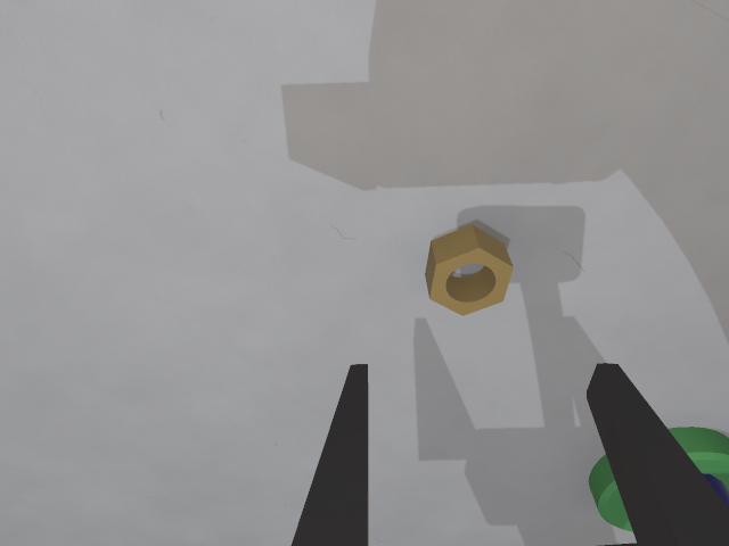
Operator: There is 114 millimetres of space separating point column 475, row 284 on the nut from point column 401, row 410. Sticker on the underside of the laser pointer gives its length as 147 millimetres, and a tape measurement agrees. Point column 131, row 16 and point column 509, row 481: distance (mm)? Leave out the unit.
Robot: 375
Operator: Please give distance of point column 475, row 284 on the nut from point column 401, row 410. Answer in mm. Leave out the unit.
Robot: 114
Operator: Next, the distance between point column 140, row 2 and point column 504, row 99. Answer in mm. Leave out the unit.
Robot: 144
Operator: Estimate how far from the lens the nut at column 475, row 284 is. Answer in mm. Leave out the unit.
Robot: 283
